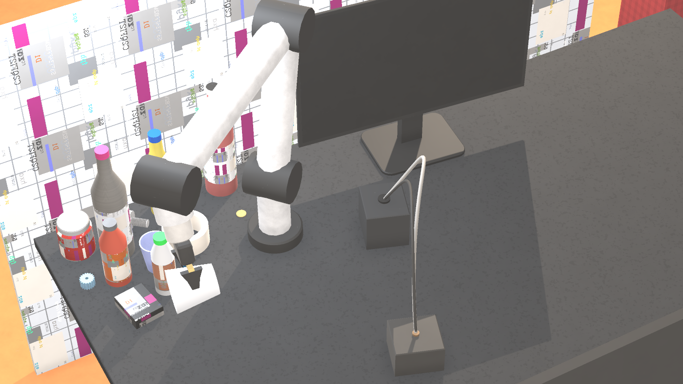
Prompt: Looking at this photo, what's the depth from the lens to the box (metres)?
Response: 3.01

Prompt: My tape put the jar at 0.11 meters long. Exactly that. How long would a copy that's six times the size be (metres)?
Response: 0.66

